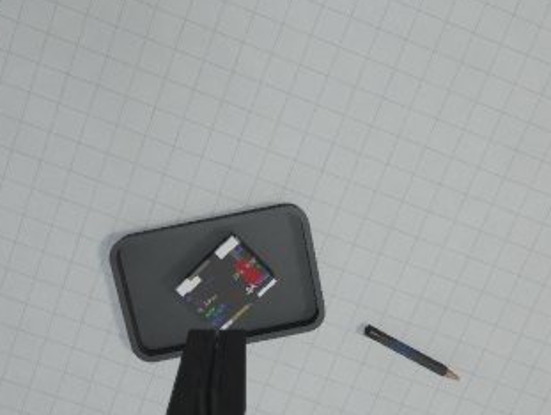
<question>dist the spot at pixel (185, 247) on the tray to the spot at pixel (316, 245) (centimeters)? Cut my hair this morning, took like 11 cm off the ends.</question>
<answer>11.4</answer>
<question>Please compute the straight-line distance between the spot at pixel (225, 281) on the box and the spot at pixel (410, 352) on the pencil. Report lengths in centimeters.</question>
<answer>17.8</answer>
